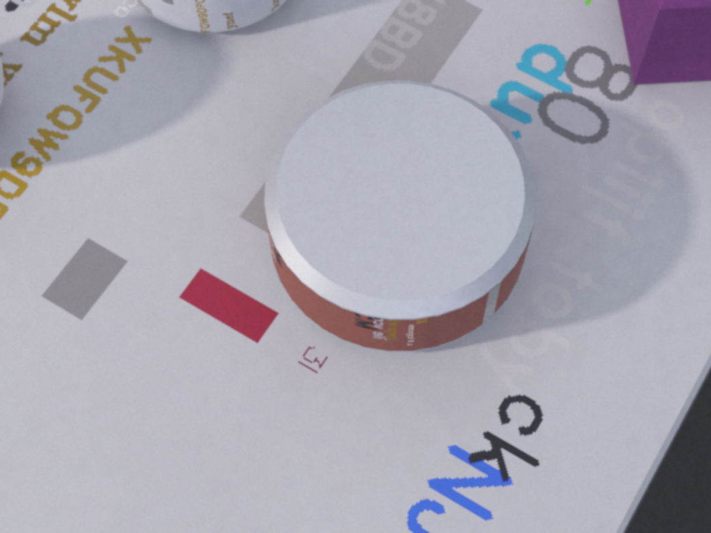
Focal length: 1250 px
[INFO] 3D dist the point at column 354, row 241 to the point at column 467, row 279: 0.036 m
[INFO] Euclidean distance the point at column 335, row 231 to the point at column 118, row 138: 0.1 m
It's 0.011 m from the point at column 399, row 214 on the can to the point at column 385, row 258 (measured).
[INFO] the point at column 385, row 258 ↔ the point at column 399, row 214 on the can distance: 0.011 m
